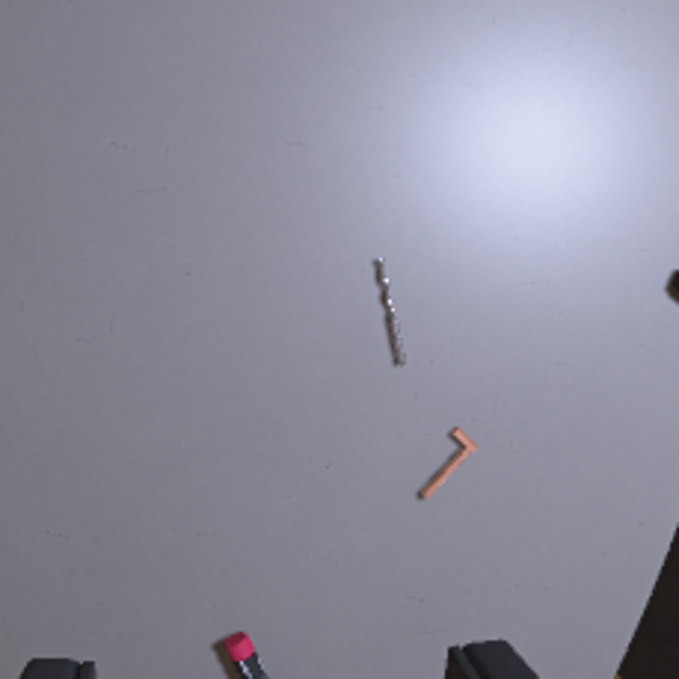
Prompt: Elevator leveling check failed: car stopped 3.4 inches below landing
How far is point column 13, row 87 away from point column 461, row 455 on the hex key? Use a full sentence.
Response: In the real scene, point column 461, row 455 on the hex key and point column 13, row 87 are separated by 11.5 inches, point to point.

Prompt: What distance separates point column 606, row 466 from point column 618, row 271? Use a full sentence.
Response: A straight line from point column 606, row 466 to point column 618, row 271 would be 4.3 inches long.

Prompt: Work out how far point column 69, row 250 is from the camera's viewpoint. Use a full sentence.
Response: Seen from the camera, point column 69, row 250 lies at a depth of 12.9 inches.

